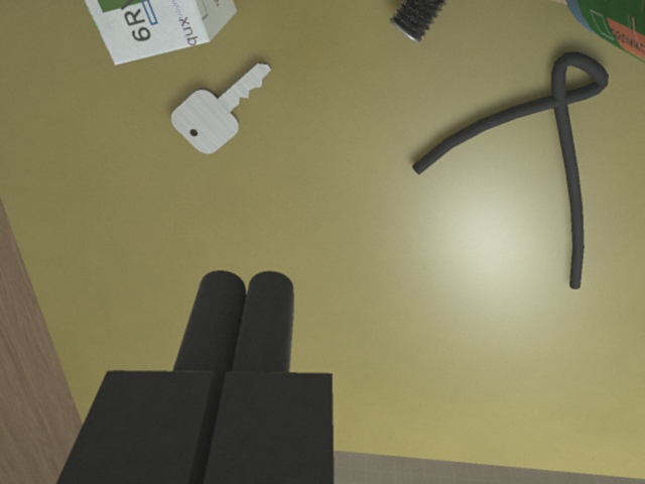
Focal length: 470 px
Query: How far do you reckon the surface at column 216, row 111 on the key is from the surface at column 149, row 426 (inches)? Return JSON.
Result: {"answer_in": 6.4}
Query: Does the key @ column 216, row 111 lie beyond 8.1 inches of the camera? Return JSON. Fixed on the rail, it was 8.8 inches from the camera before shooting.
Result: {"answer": true}
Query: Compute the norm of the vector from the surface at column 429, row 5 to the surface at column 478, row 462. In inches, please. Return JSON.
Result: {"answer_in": 14.5}
